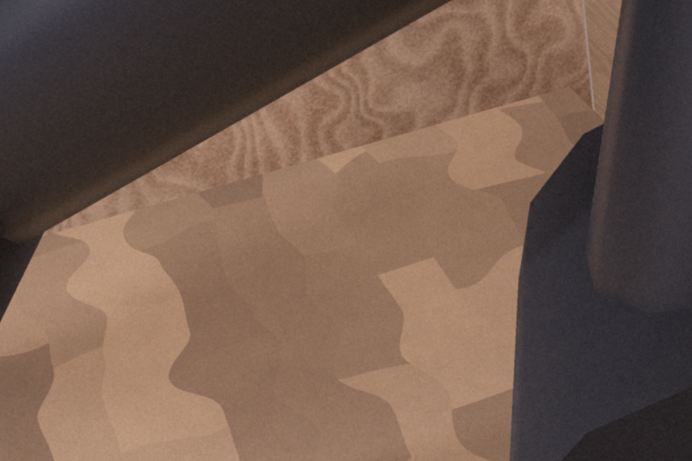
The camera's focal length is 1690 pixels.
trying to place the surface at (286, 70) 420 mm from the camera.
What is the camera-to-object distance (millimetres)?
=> It's 362 mm away.
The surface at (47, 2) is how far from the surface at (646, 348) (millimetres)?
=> Roughly 149 mm.
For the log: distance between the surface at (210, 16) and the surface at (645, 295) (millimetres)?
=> approx 105 mm
